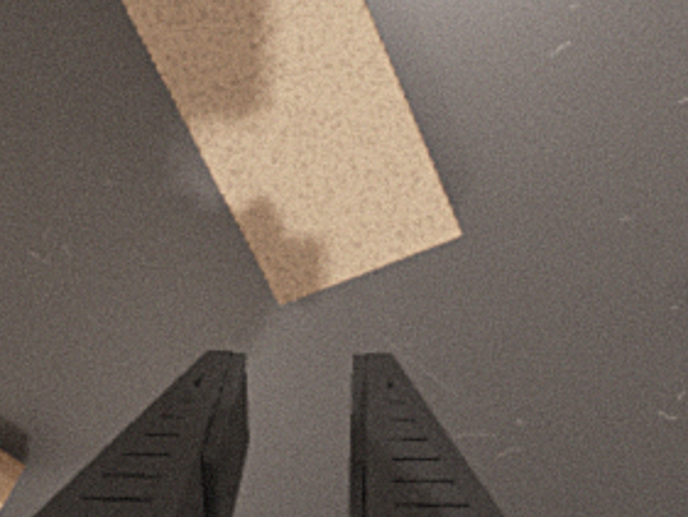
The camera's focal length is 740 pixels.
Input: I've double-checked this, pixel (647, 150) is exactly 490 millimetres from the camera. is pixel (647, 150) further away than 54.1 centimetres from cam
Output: no
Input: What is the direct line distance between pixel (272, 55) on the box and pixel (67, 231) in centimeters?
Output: roughly 20.3 centimetres
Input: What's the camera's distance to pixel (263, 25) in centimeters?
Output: roughly 42 centimetres
